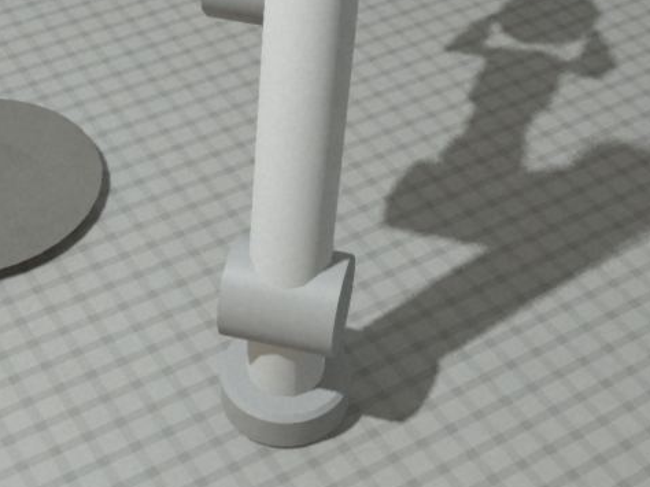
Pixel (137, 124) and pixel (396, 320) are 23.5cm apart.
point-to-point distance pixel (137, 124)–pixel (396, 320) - 23.5cm.
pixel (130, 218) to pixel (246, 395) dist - 17.4cm.
